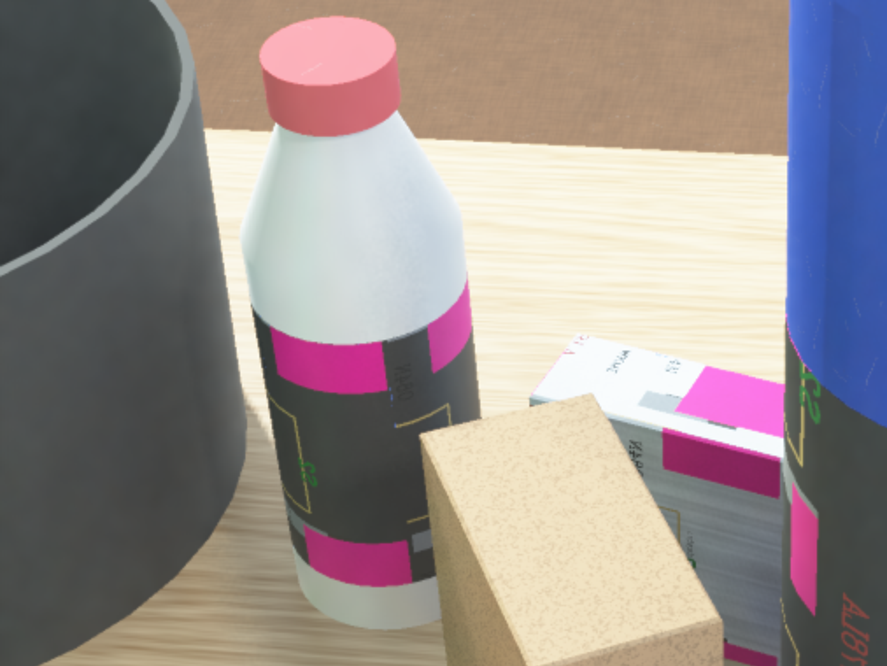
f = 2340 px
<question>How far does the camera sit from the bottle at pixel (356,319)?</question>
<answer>The z-distance from the camera to the bottle at pixel (356,319) is 53.6 cm.</answer>
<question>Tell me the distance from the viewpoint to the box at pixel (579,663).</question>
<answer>Seen from the camera, the box at pixel (579,663) lies at a depth of 45.2 cm.</answer>
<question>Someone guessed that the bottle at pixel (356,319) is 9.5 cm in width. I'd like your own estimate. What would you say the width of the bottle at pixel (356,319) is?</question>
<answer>The width of the bottle at pixel (356,319) is 5 cm.</answer>
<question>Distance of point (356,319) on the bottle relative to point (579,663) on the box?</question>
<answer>A straight line from point (579,663) on the box to point (356,319) on the bottle would be 12.5 cm long.</answer>
